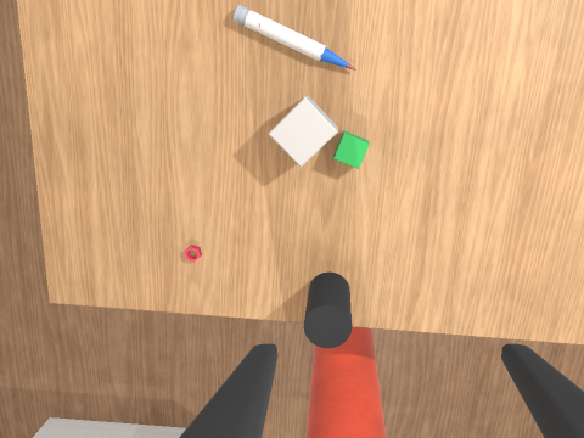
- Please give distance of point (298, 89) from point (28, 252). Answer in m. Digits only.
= 1.384
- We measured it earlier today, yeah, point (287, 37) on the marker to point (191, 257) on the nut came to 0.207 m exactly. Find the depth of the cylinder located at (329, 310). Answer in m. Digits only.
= 0.359
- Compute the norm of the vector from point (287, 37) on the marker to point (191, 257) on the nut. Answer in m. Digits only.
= 0.207
